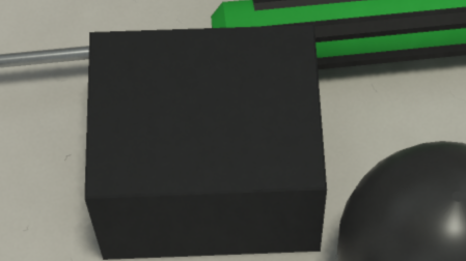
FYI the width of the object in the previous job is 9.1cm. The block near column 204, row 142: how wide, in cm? 4.8
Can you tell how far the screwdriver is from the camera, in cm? 26
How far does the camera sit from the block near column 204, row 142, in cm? 23.1
